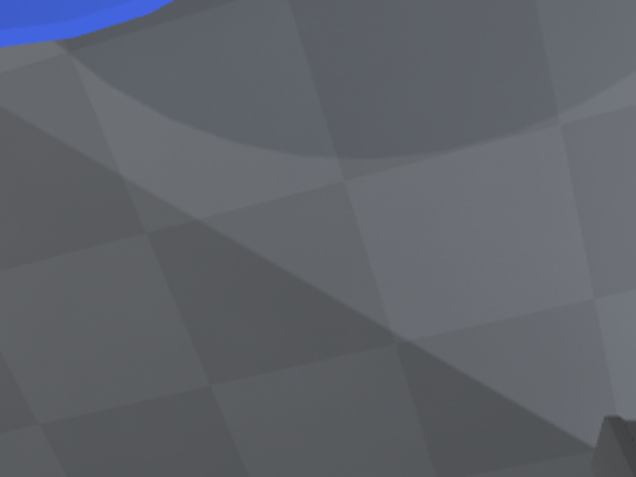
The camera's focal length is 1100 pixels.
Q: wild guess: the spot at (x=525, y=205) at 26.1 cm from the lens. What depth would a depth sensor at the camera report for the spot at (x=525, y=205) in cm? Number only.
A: 24.8
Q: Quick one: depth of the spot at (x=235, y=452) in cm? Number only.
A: 28.5
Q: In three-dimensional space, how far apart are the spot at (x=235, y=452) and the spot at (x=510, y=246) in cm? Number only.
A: 8.9
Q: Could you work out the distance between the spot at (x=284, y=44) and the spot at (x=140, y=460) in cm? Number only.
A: 12.1
